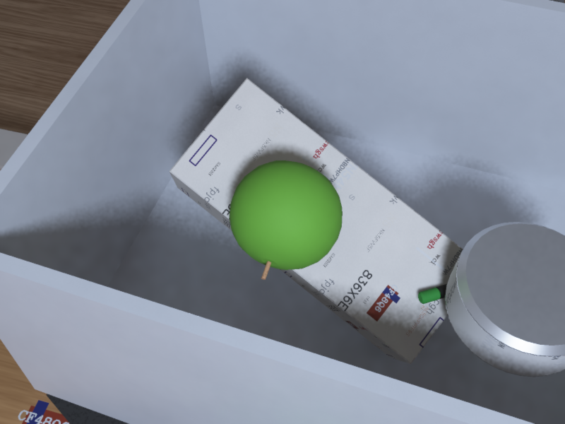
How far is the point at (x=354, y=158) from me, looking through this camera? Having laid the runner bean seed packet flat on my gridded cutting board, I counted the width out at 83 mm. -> 650 mm
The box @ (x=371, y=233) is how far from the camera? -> 471 mm
